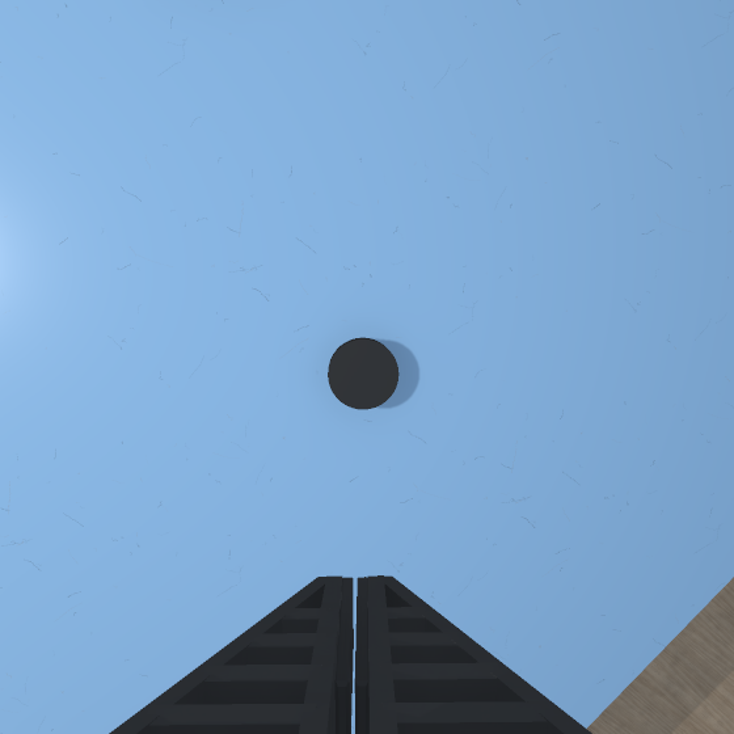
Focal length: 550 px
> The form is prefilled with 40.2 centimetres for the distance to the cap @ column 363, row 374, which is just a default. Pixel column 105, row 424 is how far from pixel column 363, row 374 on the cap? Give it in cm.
17.5 centimetres
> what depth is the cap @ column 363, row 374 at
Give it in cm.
35.3 centimetres
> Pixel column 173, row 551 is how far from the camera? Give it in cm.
37.6 centimetres
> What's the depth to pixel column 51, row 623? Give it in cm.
37.9 centimetres
